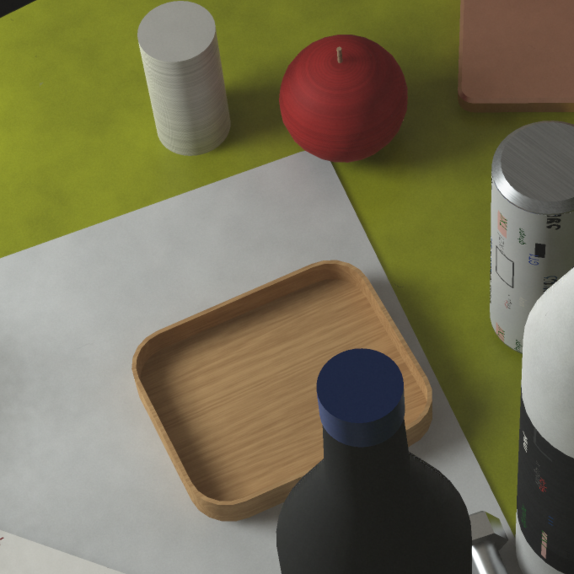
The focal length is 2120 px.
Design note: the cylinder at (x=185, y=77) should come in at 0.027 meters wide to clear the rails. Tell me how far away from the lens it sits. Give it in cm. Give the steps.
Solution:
Actual size ≈ 4.0 cm
Edge pixels: (148, 85), (221, 71)
Size in pixels = √((221 − 148)² + (85 − 71)²) = 74 px
Distance = focal length × actual size / size in pixels = 2120 × 4.0 / 74 = 114.6 cm
